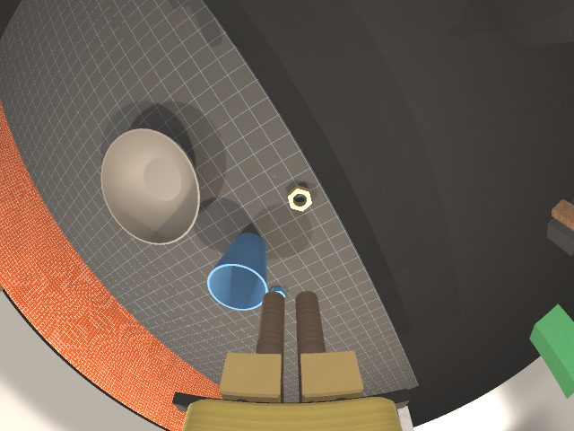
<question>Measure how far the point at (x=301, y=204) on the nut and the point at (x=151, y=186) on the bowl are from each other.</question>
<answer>256 mm.</answer>
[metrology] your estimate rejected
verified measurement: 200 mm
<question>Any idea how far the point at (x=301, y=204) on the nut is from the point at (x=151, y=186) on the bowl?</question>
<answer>200 mm.</answer>
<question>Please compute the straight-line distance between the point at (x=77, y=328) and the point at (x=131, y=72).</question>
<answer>479 mm.</answer>
